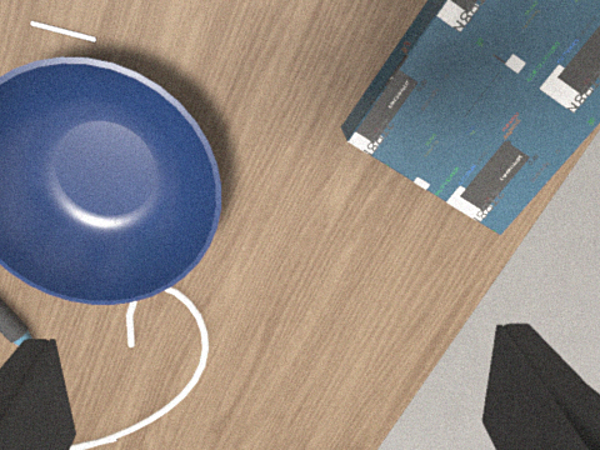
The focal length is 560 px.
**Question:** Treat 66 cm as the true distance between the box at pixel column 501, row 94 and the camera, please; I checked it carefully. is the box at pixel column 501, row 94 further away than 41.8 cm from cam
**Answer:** yes

